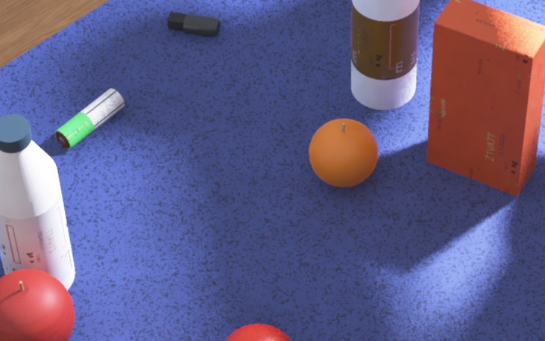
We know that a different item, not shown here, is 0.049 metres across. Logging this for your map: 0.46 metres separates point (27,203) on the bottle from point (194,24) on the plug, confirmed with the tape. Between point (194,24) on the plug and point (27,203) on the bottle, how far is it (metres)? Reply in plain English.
I get 0.46 metres.
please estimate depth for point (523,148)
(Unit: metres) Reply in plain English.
The depth is 2.04 metres.
